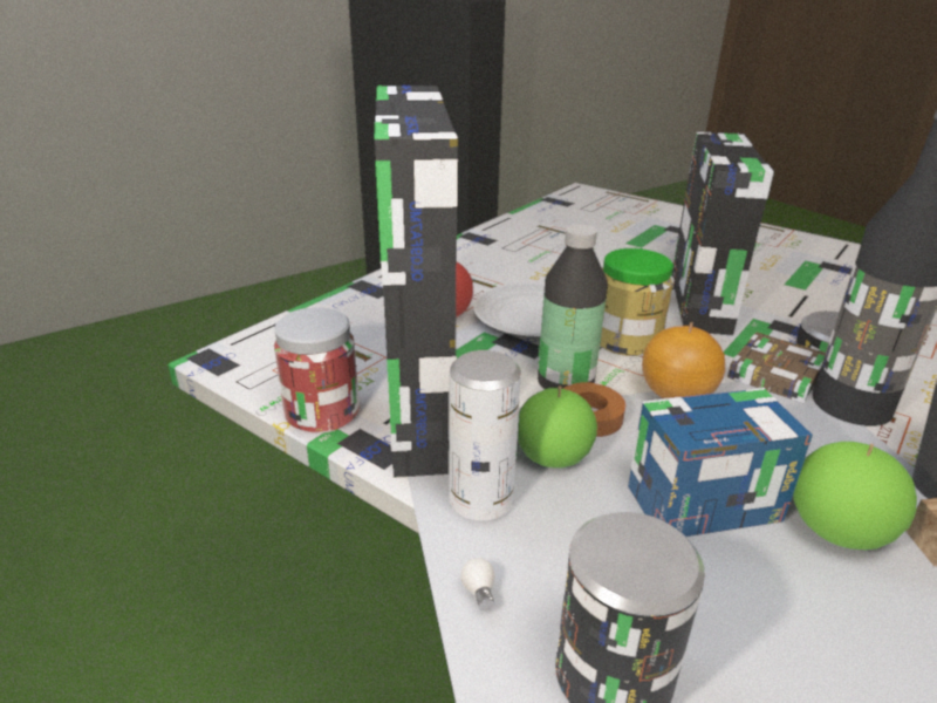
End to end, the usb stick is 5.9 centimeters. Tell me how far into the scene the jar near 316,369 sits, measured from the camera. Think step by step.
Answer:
Actual size ≈ 11.6 cm
Endpoints: (311, 309), (321, 432)
Size in the image = √((321 − 311)² + (432 − 309)²) = 123 px
Focal length ≈ 680 px
Depth = focal length × actual size ÷ size in the image = 680 × 11.6 ÷ 123 = 64.1 cm
